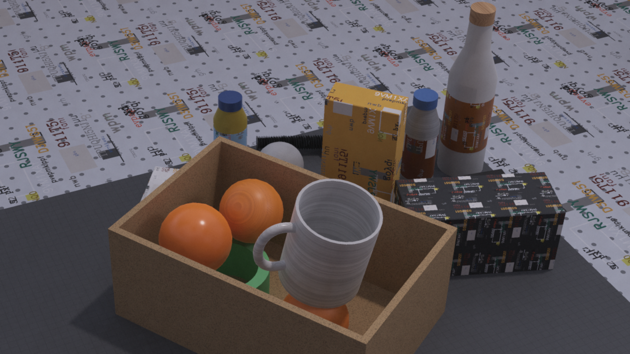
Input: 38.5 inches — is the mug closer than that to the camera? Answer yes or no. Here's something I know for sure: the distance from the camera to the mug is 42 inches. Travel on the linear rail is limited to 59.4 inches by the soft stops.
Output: No.
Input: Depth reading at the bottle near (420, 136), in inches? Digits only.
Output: 53.3
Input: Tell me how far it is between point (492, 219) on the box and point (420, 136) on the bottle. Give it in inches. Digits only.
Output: 6.7
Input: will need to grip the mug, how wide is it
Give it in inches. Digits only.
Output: 5.1
